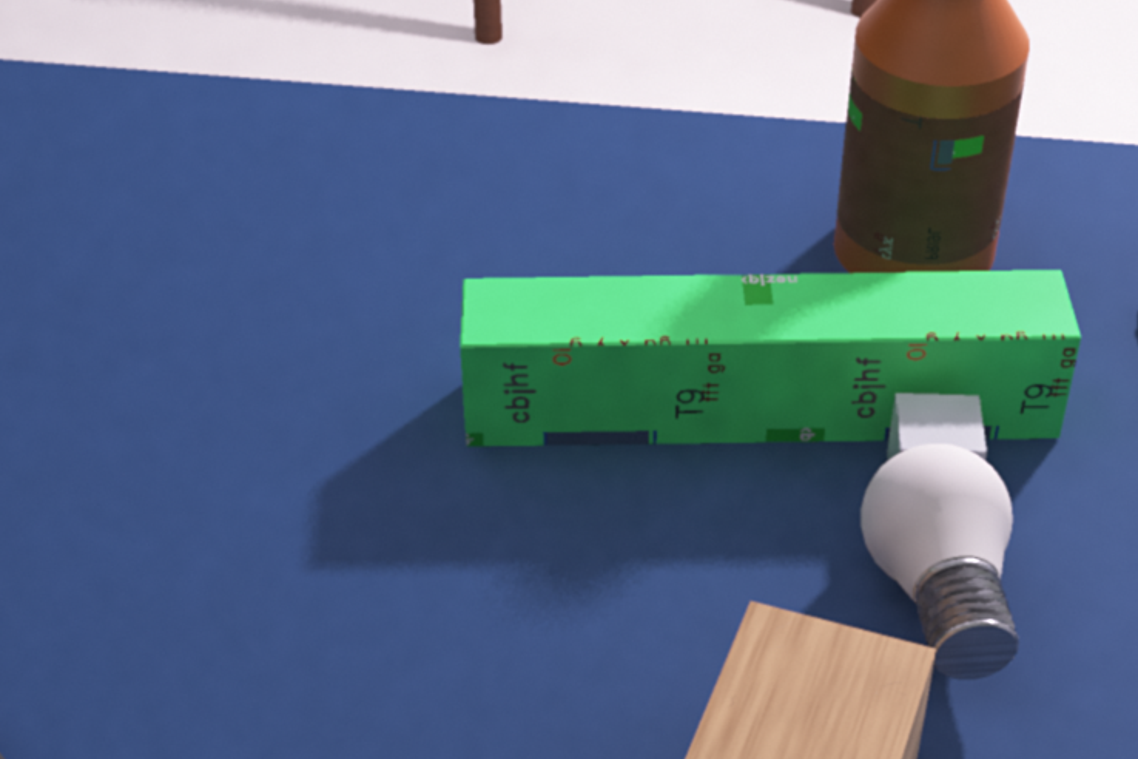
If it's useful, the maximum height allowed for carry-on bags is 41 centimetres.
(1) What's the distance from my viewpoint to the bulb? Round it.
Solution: 59 centimetres
